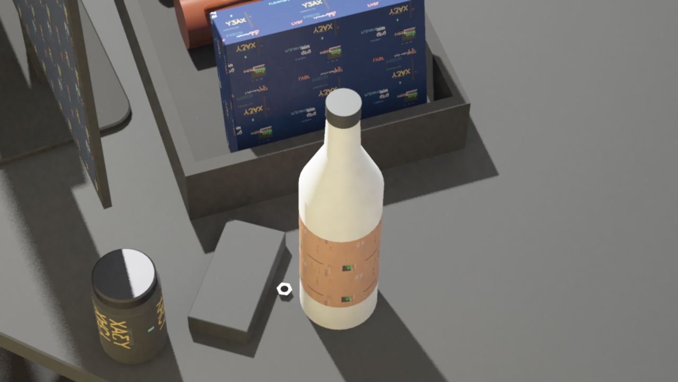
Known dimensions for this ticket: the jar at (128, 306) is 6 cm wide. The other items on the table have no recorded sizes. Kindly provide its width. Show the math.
True size ≈ 6.0 cm (your figure)
There's nothing to calculate: the width is 6.0 cm.
